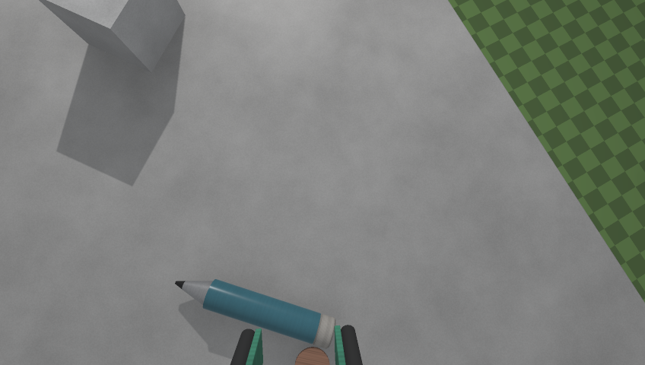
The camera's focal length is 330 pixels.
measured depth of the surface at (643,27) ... 44.4 in.
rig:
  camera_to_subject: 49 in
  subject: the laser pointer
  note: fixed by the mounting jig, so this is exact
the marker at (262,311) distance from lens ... 7 in.
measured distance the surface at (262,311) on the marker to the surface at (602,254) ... 8.4 in.
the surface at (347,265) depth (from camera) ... 7.9 in.
